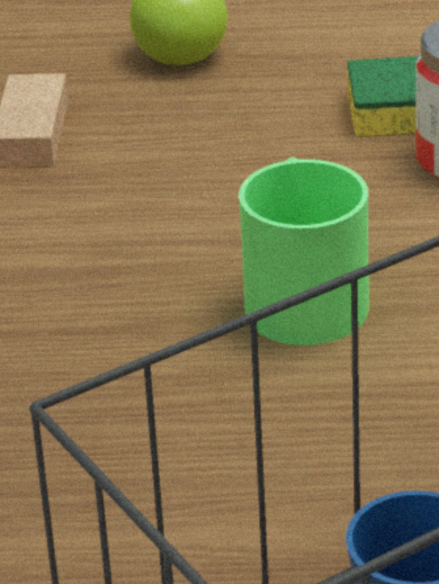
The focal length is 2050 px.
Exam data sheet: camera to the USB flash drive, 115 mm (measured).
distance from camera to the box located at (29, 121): 1405 mm
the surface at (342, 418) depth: 1160 mm
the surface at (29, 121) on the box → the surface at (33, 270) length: 150 mm
